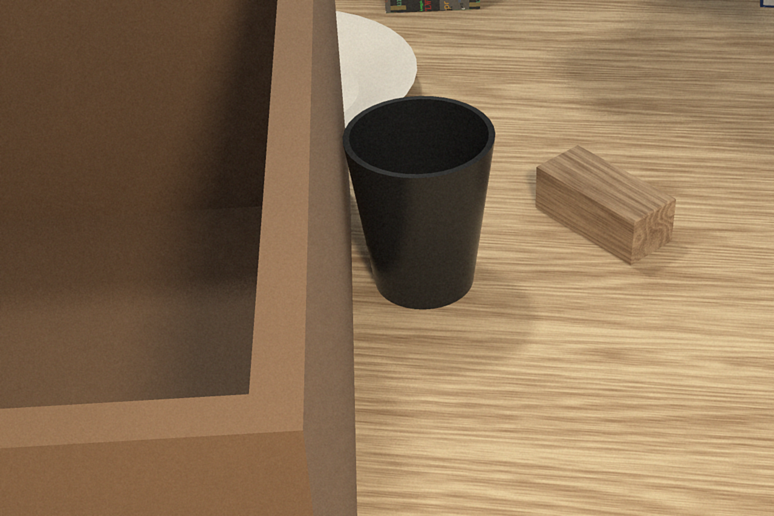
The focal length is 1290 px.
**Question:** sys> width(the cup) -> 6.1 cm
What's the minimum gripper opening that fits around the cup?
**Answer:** 6.1 cm

